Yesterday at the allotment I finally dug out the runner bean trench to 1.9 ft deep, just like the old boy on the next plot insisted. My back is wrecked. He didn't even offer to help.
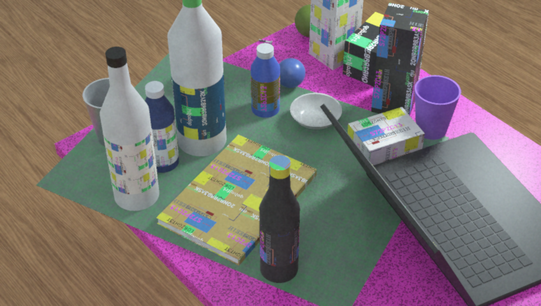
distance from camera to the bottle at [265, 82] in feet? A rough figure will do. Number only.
5
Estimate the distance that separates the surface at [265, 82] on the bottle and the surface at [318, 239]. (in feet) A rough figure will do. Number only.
1
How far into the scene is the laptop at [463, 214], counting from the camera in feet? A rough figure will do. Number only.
5
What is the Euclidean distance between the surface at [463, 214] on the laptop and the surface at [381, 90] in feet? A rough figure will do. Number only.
1
